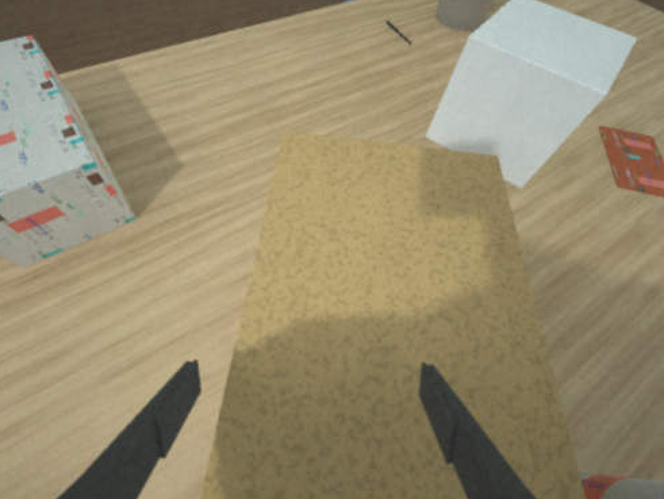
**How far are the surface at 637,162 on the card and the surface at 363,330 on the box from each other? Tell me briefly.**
Close to 357 millimeters.

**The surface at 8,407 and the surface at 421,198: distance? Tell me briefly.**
It comes to 245 millimeters.

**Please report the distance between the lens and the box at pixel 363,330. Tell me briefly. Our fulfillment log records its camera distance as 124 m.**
Roughly 124 millimeters. The 124 m figure must have the wrong number or unit.

